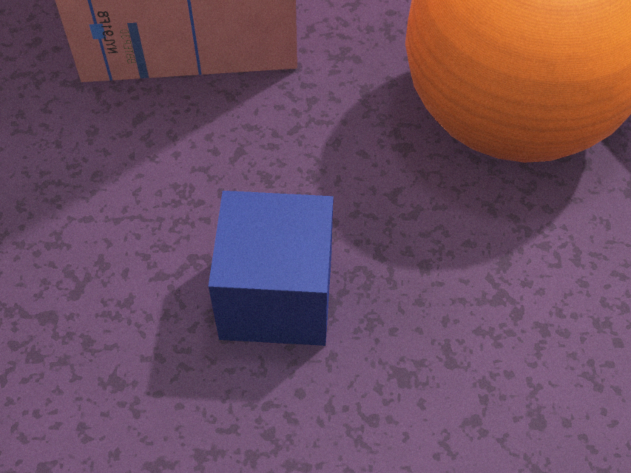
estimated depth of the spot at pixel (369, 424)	20.2 centimeters
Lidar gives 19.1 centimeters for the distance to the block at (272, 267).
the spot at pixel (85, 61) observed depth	24.7 centimeters
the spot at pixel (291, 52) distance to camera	25.1 centimeters
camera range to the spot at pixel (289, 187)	23.4 centimeters
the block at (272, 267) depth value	19.1 centimeters
